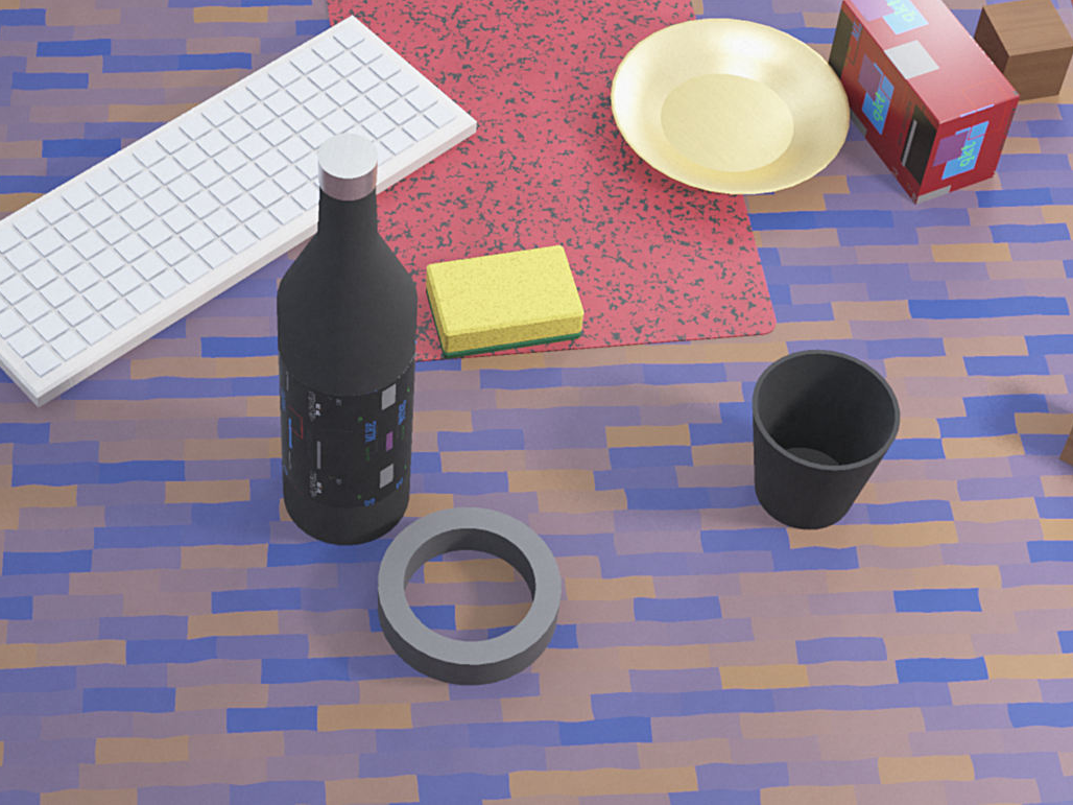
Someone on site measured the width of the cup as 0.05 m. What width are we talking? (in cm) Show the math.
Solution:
Physical span ~ 5.0 cm, as given
No estimate is needed, so the answer is 5.0 cm.
